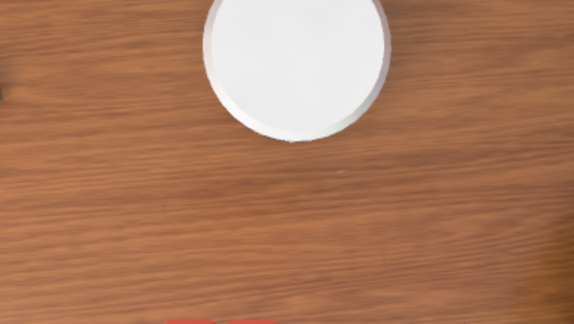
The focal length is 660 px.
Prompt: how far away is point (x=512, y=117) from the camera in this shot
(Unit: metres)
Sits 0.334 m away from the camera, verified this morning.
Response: 0.334

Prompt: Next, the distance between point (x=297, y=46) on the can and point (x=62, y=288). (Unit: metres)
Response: 0.164

